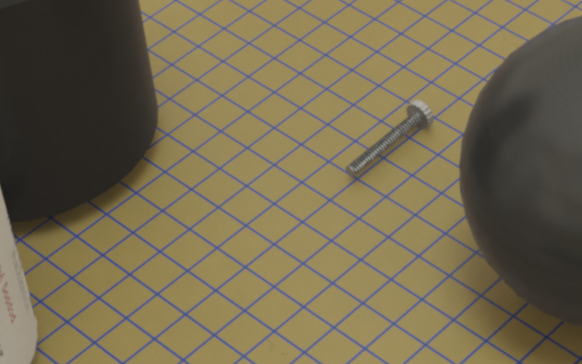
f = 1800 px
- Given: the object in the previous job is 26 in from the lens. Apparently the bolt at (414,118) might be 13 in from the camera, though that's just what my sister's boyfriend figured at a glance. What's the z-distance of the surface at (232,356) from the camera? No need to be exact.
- 15 in.
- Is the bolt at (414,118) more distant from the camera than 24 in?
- Nope.
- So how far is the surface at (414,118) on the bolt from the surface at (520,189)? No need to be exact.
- 3 in.
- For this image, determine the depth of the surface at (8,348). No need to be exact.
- 15 in.
